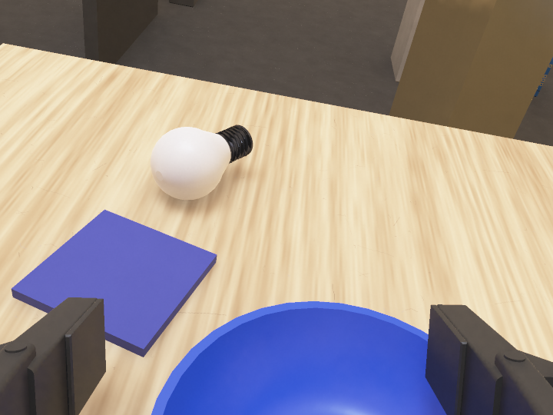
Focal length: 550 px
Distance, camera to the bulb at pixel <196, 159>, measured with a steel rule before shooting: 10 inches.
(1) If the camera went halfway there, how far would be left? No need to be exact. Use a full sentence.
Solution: That comes to 5 inches.
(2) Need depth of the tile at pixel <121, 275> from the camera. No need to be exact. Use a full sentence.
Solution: Relative to the camera, the tile at pixel <121, 275> sits at a depth of 9 inches.
